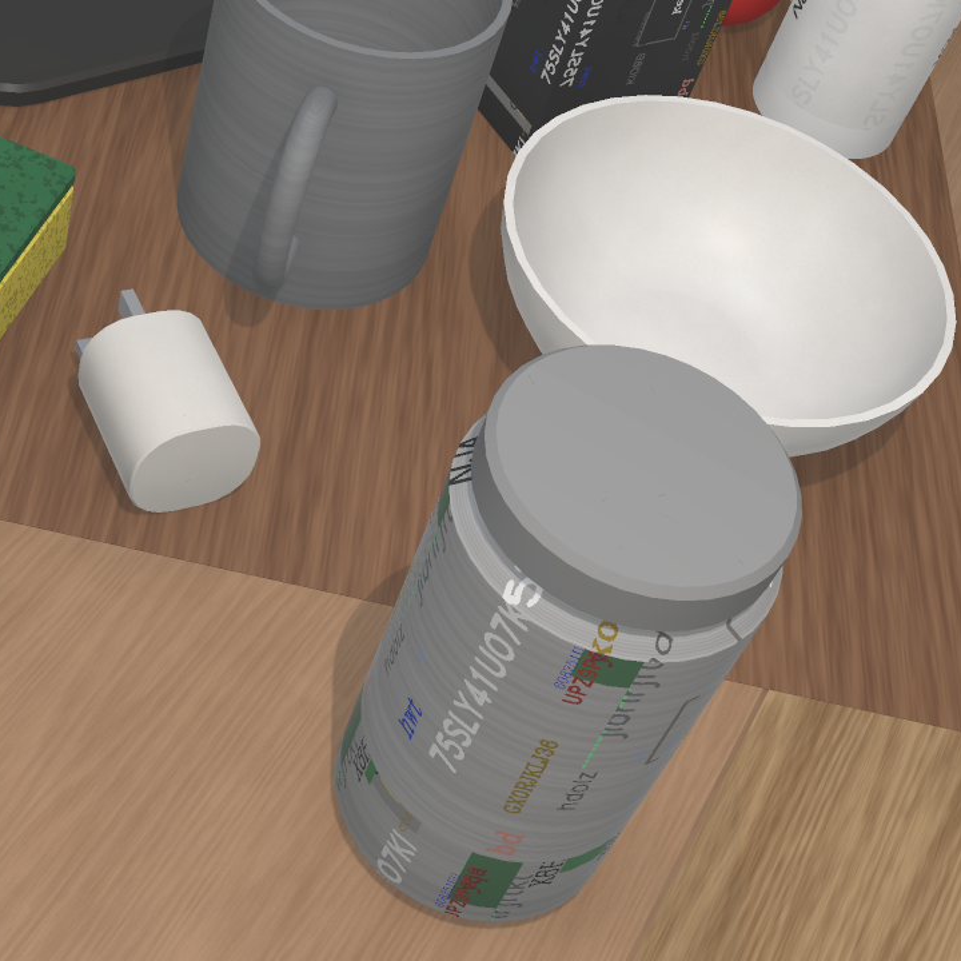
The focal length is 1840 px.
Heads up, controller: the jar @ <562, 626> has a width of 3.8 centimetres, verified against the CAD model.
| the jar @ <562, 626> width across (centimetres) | 3.8 |
